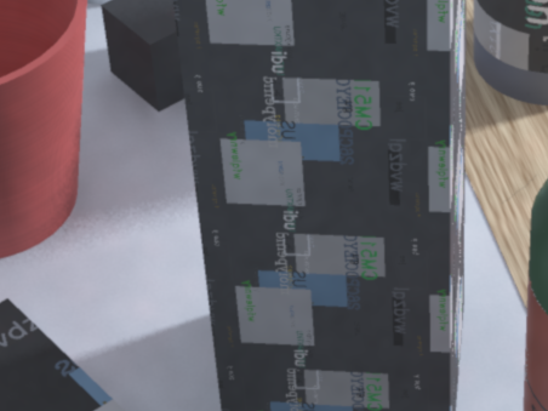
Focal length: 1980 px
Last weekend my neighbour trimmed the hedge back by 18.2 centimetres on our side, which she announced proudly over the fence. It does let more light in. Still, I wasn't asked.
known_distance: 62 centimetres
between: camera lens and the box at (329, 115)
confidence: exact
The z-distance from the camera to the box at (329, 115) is 62 centimetres.
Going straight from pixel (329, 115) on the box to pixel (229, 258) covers 7.4 centimetres.
